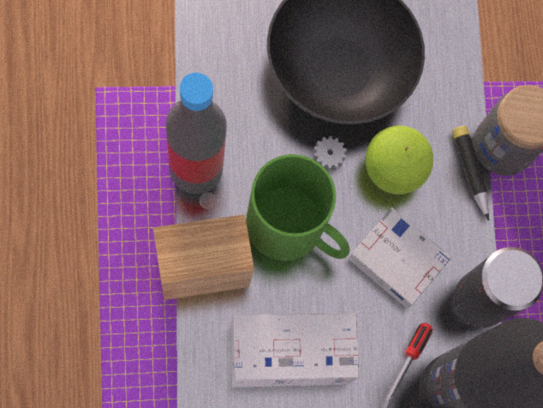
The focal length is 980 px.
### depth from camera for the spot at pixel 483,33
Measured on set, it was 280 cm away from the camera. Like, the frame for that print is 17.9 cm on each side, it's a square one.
It's 280 cm away.

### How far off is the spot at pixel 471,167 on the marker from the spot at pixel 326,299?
28.9 cm

